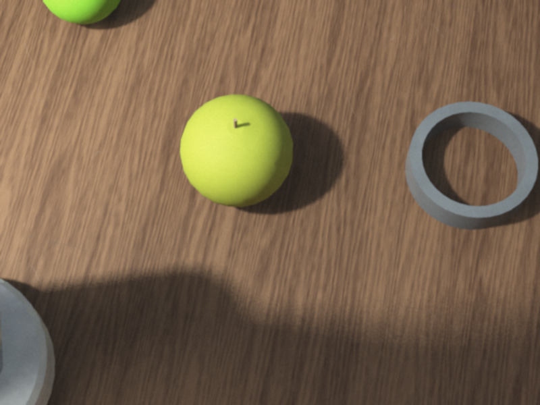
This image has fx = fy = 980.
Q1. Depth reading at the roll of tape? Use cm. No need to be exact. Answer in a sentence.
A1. The depth is 74 centimeters.

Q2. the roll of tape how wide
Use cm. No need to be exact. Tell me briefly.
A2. Maybe 9 centimeters.

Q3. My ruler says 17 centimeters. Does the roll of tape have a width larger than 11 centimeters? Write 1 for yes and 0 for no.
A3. 1

